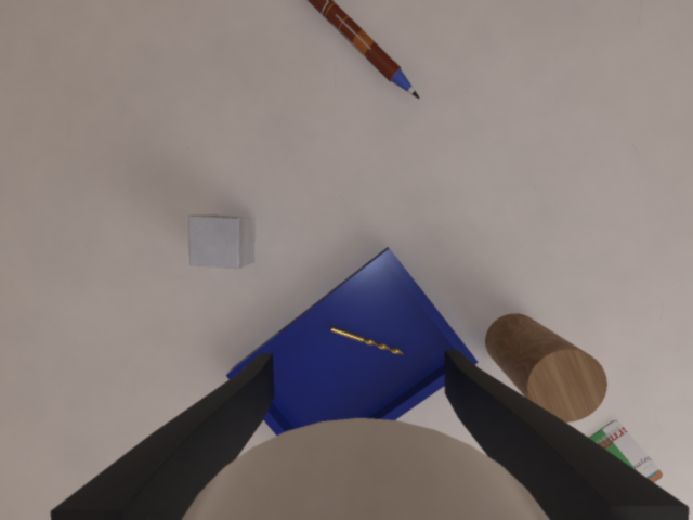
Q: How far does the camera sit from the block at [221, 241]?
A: Roughly 211 mm from the viewpoint.
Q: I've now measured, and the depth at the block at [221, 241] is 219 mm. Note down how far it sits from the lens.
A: It's 219 mm.
